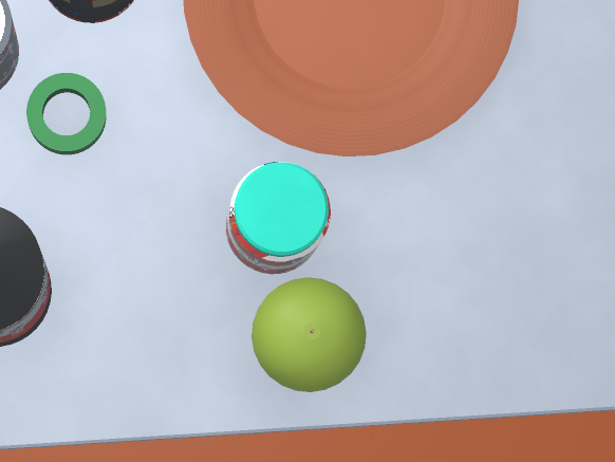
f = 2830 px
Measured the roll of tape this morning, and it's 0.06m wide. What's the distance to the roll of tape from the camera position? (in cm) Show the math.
Actual size ≈ 6.0 cm (your figure)
Edges: (26, 114), (106, 114)
Size in pixels = 106 - 26 = 80 px
Distance from the camera = focal length · actual size / size in pixels = 2830 · 6.0 / 80 = 212.2 cm
